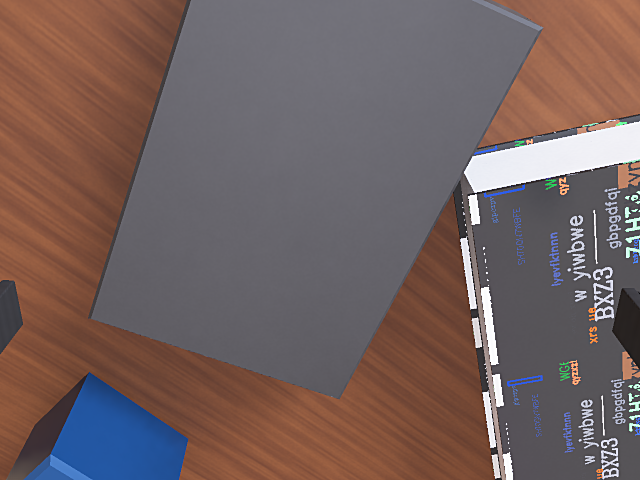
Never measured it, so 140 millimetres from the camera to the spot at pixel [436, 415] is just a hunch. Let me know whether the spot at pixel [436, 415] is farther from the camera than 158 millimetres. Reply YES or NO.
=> YES.
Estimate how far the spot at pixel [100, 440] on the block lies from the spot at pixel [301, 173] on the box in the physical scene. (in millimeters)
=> Straight line: 92 millimetres.
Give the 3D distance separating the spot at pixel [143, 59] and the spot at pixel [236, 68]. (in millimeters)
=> 32 millimetres or so.
